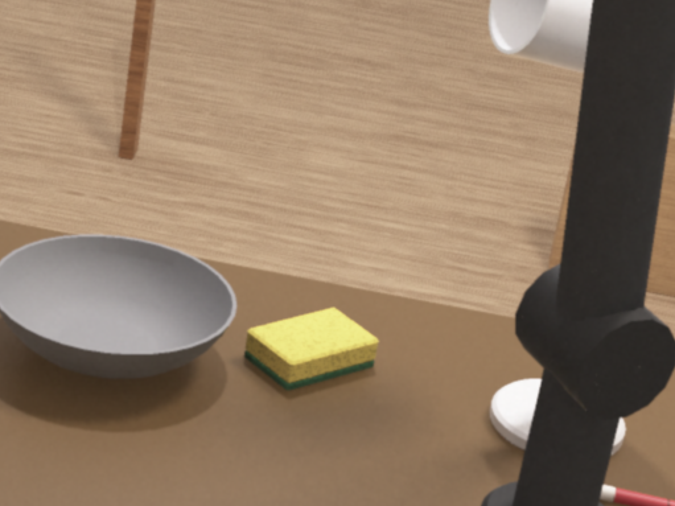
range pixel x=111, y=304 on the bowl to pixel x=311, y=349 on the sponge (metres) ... 0.17
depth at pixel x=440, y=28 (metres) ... 5.04
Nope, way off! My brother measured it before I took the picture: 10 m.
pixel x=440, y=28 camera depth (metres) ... 10
